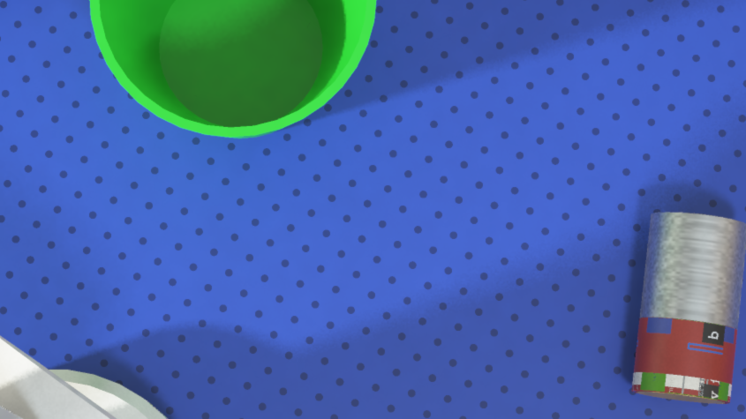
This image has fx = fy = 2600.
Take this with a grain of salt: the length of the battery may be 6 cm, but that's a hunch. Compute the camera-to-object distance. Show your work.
Real span ≈ 6.3 cm
Opposite edges: (680, 400), (700, 213)
Span in pixels = √((700 - 680)² + (400 - 213)²) = 188 px
Depth = focal length · real span / span in pixels = 2600 · 6.3 / 188 = 87.1 cm
